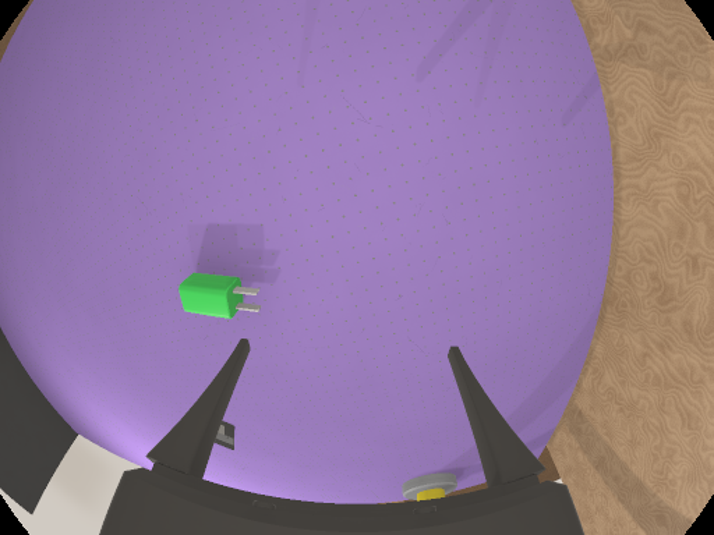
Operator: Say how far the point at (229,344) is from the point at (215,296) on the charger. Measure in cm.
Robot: 6.9
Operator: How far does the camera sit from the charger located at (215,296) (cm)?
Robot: 14.9
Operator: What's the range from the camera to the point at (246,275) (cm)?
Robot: 17
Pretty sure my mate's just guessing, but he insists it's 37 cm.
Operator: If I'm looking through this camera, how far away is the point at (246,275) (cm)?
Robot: 17
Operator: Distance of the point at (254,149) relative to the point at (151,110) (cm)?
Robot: 9.4
